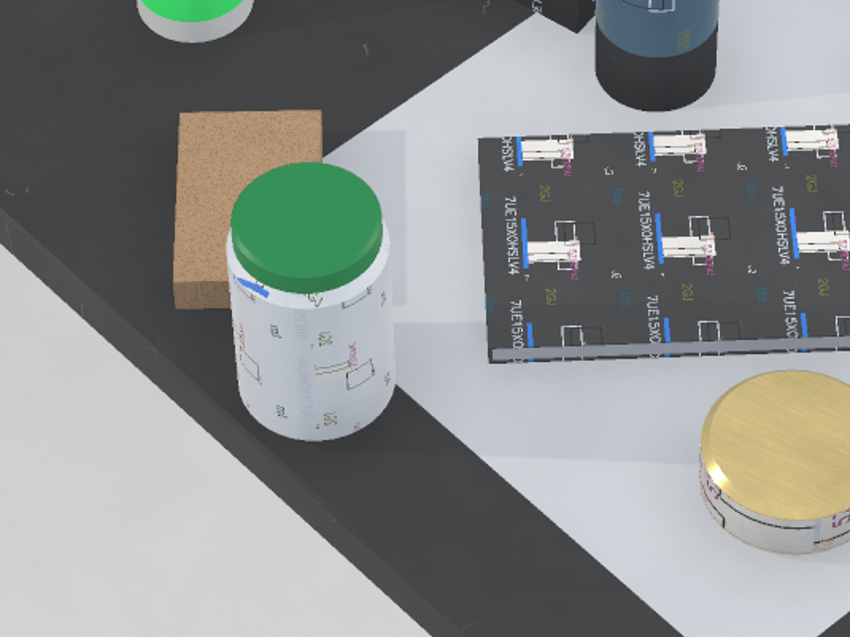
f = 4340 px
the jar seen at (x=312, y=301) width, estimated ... 7 cm
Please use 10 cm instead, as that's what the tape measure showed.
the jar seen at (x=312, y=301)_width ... 10 cm
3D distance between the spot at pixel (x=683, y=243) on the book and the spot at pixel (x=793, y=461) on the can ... 21 cm
